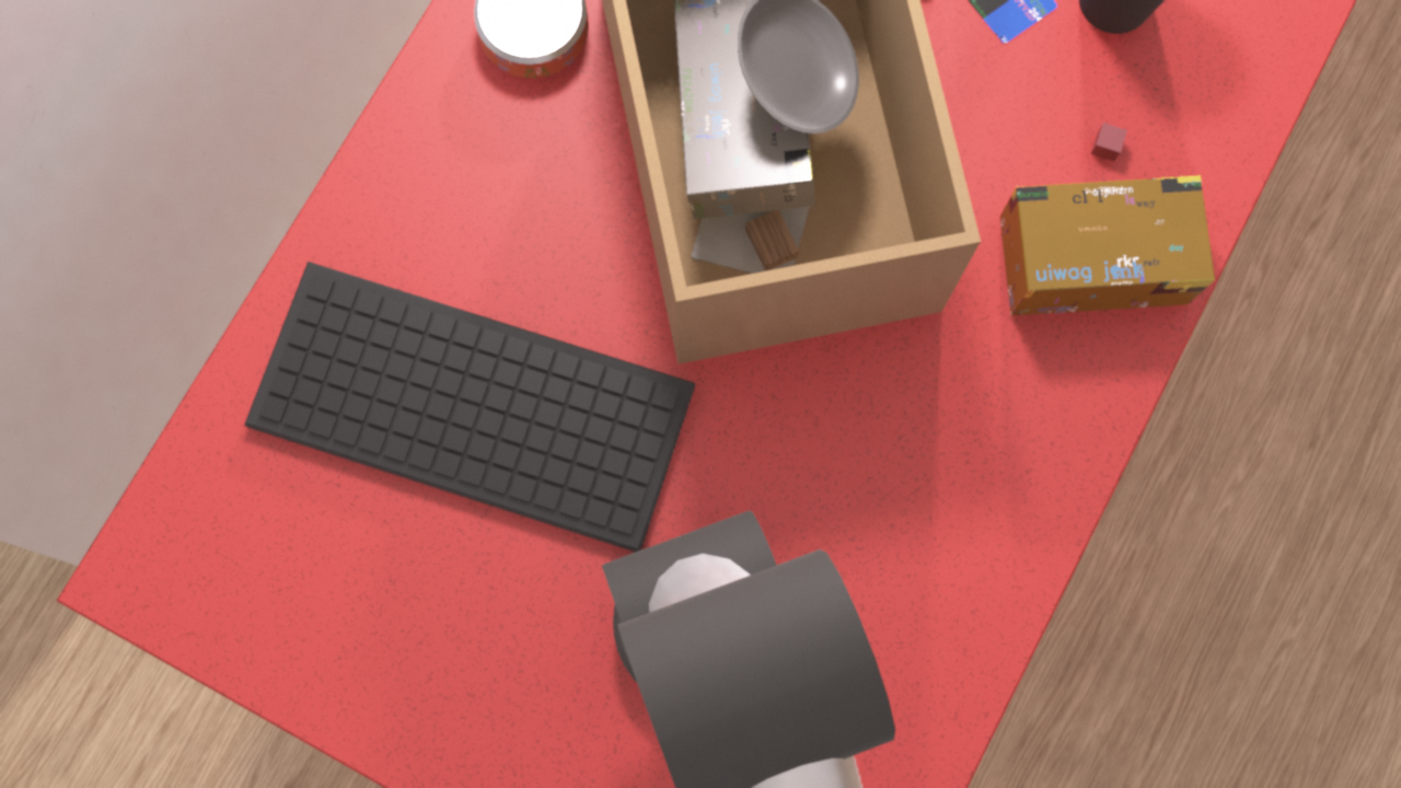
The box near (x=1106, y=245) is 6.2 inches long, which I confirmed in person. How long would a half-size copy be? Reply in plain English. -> That comes to 3.1 inches.
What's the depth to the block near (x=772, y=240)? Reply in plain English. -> That's 53.5 inches.
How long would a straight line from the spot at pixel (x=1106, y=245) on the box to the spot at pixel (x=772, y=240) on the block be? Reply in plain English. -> Straight line: 10.4 inches.
